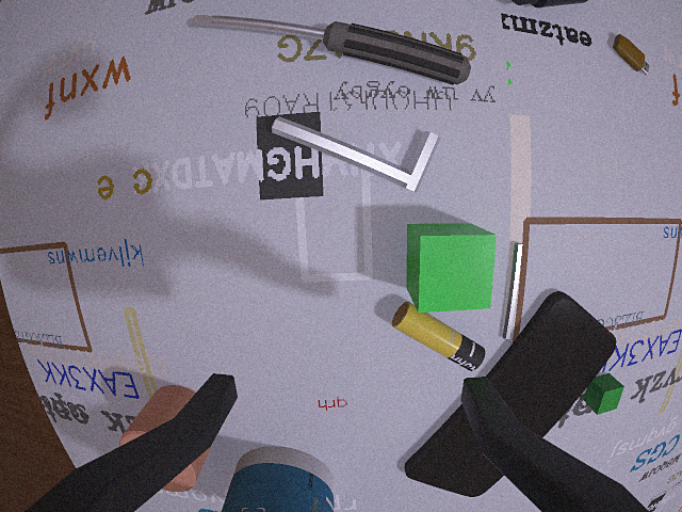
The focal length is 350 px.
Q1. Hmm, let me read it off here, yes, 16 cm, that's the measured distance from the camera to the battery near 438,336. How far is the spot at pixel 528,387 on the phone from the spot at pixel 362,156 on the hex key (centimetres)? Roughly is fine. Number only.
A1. 16

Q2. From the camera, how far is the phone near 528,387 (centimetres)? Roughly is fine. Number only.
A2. 17

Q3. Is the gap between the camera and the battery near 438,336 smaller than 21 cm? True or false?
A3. true

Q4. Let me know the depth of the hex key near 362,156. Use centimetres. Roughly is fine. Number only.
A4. 15

